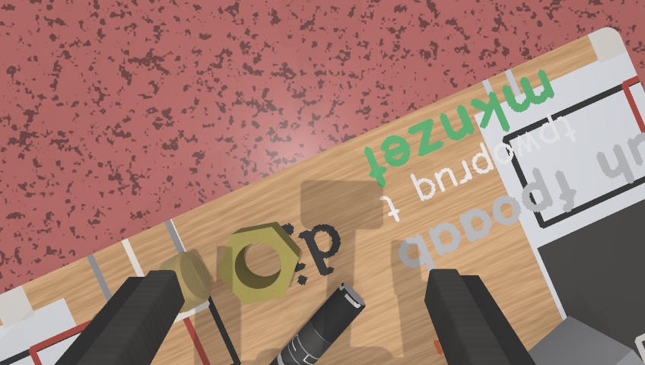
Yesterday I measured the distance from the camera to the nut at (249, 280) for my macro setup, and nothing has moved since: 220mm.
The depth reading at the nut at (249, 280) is 220mm.
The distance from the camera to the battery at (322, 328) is 215mm.
